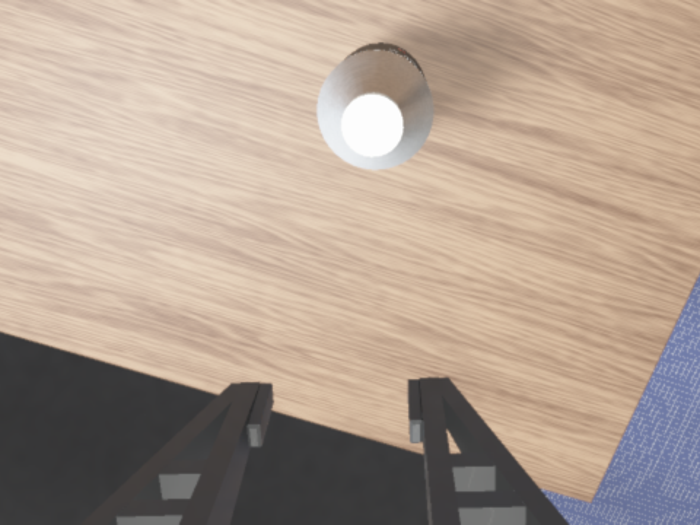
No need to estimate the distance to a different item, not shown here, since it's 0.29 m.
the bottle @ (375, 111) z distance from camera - 0.38 m
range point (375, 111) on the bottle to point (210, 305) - 0.28 m
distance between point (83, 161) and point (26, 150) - 0.04 m
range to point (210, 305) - 0.61 m
